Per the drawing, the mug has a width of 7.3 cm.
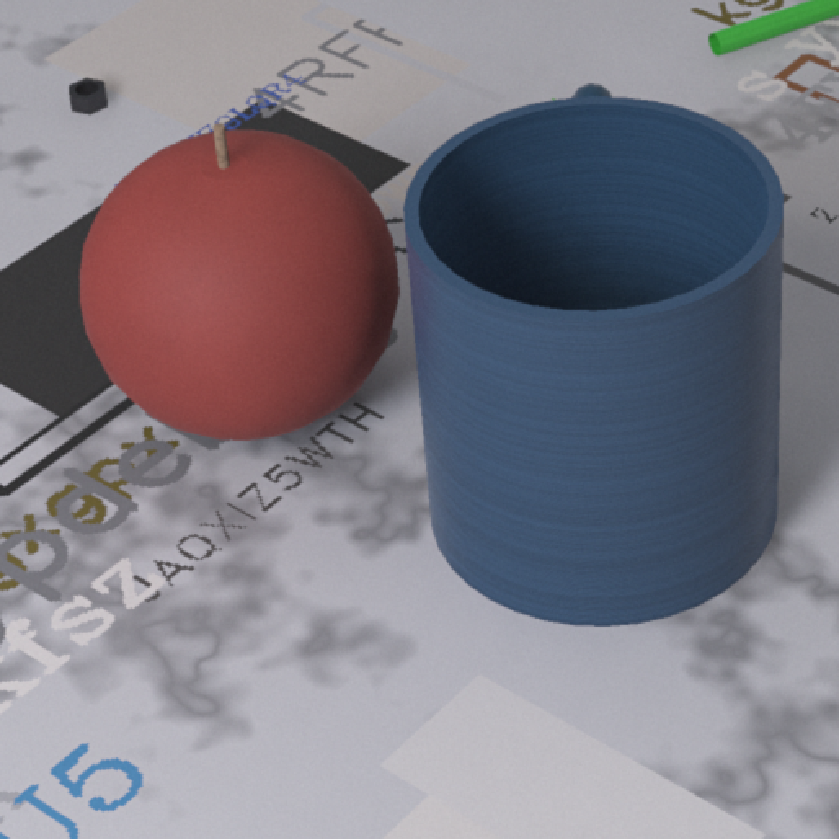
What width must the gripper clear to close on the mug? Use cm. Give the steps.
True size ≈ 7.3 cm (your figure)
So the width is 7.3 cm.
